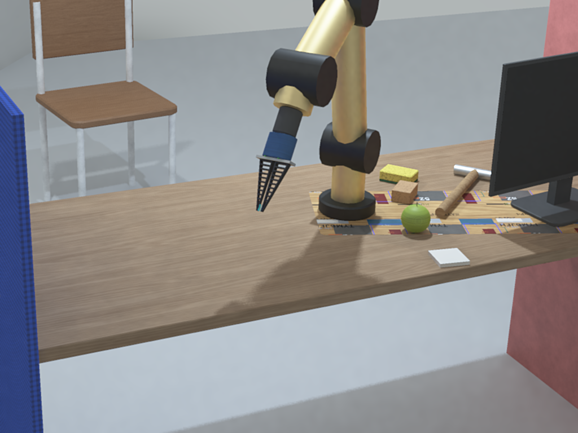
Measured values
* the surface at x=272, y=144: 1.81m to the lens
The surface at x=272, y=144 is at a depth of 1.81m.
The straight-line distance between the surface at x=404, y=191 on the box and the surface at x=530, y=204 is 0.25m.
